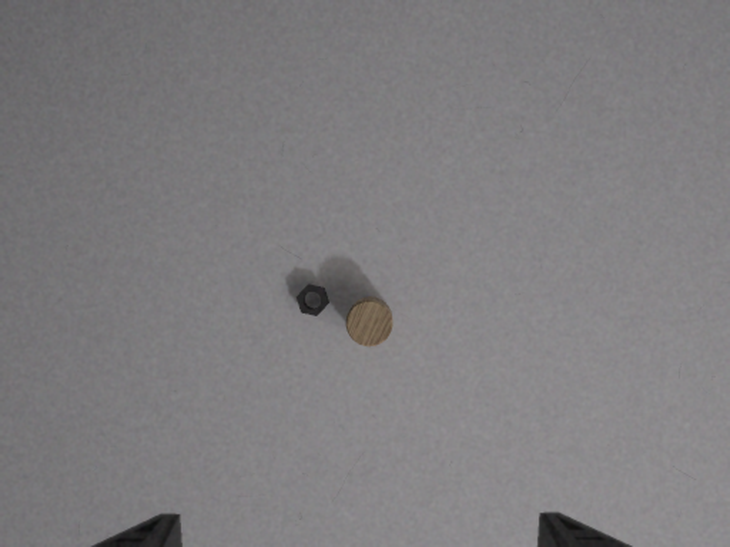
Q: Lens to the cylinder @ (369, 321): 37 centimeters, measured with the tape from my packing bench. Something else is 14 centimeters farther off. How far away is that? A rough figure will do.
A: 51 centimeters
